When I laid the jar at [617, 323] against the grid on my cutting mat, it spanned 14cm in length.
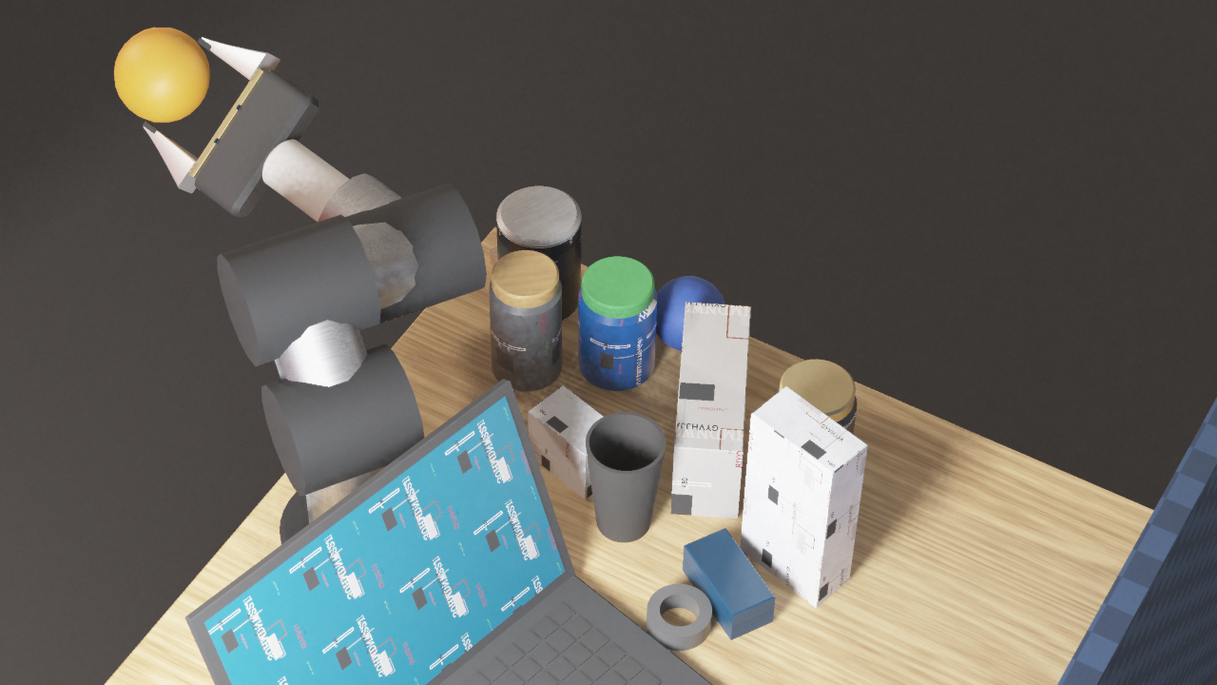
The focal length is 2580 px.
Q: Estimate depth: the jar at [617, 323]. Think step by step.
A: Physical size: about 14.0 cm, as given
Edge pixels: (617, 257), (617, 390)
Size in the image = 390 - 257 = 133 px
Depth = focal length * physical size / size in the image = 2580 * 14.0 / 133 = 271.6 cm
